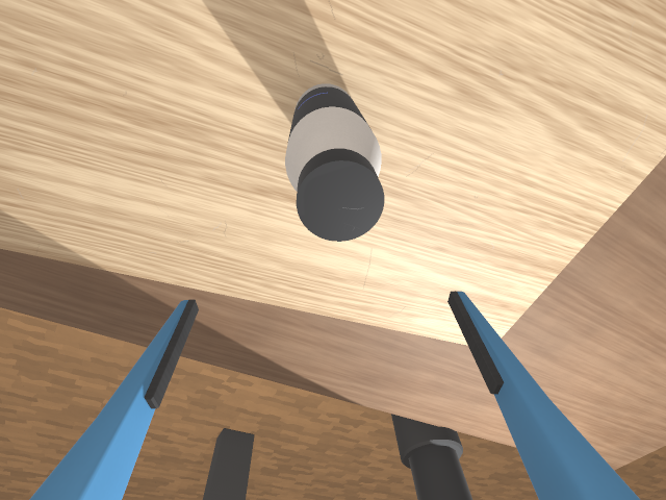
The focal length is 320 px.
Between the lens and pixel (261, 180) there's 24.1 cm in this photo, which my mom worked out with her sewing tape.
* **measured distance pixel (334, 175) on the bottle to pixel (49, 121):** 22.1 cm
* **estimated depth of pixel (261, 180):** 24.1 cm
